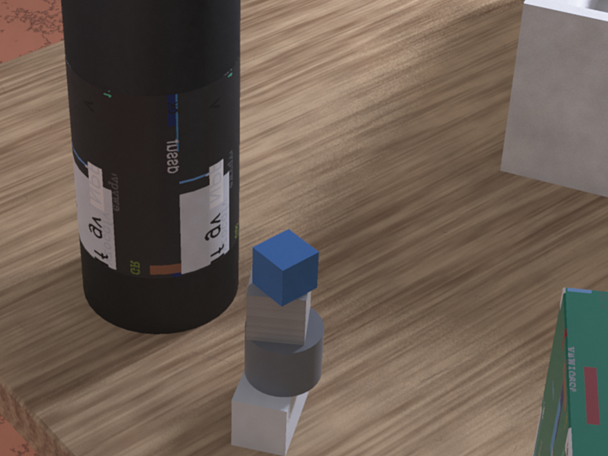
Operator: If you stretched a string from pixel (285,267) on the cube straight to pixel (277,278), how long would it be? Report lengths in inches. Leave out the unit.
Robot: 0.3
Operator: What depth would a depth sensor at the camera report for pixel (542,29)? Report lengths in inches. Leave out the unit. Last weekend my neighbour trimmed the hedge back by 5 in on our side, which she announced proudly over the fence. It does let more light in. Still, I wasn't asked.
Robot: 34.8
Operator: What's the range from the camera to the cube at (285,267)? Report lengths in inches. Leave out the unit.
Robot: 27.5
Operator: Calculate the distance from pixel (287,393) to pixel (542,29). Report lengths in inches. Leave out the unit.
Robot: 11.1
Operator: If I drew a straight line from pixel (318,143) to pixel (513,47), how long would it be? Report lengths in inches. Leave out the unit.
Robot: 7.3
